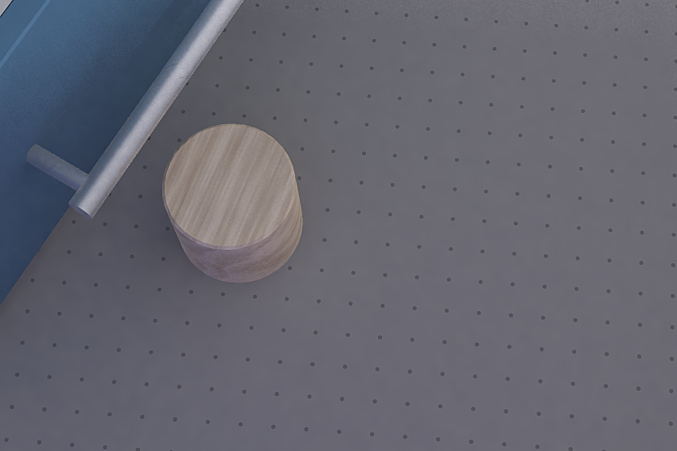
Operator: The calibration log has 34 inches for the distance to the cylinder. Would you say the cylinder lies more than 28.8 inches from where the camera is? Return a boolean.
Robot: True
